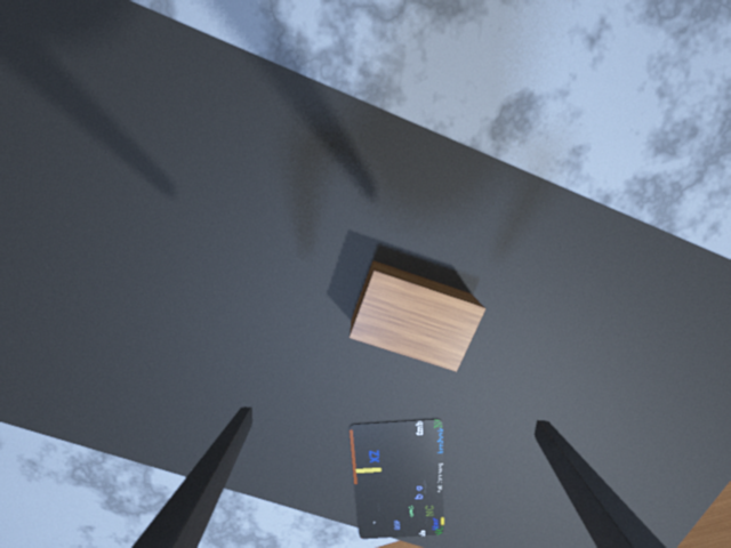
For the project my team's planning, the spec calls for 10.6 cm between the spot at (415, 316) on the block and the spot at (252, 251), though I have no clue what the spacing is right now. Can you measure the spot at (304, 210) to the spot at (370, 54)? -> Around 7.6 cm
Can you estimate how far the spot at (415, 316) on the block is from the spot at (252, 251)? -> Around 8.7 cm
